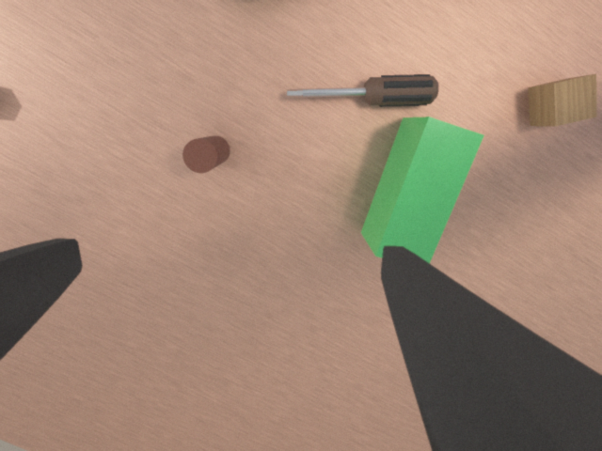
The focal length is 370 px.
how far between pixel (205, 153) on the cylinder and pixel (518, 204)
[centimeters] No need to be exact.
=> Around 22 centimeters.
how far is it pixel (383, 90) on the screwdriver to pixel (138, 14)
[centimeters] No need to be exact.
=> Around 16 centimeters.
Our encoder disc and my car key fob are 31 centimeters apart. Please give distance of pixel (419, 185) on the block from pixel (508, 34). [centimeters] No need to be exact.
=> Around 12 centimeters.
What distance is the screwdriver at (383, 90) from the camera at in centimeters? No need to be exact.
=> Around 23 centimeters.
